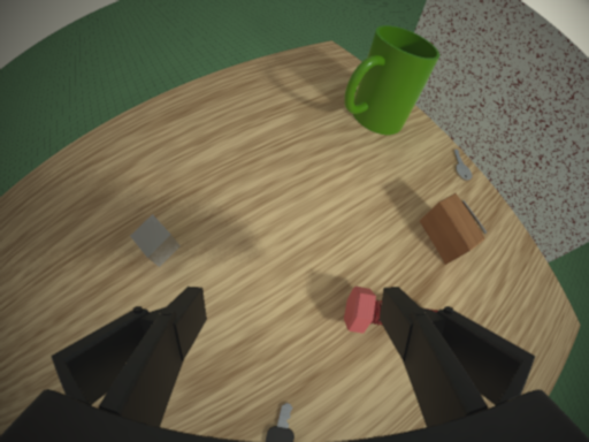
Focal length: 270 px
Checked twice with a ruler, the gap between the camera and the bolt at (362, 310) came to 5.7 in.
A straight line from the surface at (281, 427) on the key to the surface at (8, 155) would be 73.3 in long.
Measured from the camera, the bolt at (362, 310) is 5.7 in away.
